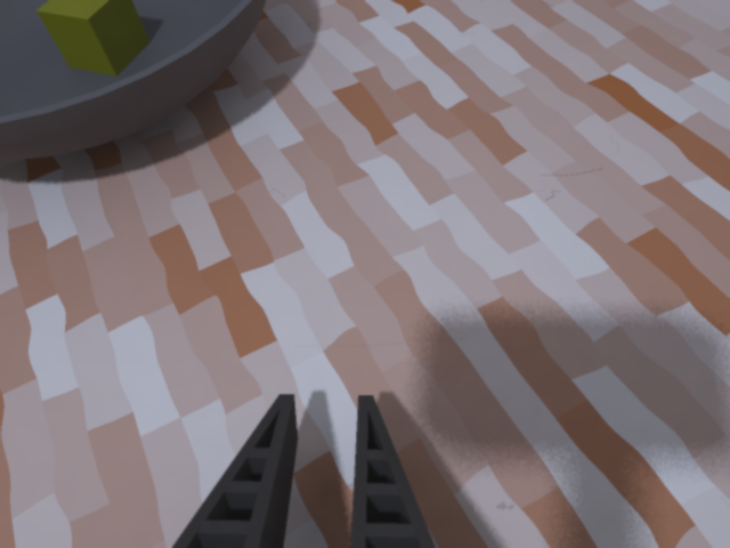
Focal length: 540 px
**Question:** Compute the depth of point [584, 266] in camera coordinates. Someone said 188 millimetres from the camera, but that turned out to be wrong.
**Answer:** Roughly 157 millimetres.

